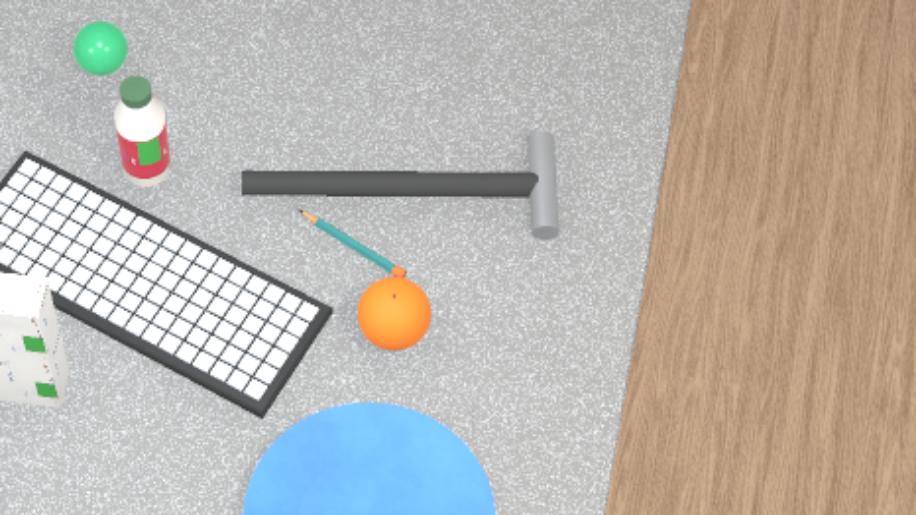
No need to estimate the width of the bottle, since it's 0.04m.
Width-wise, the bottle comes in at 0.04m.
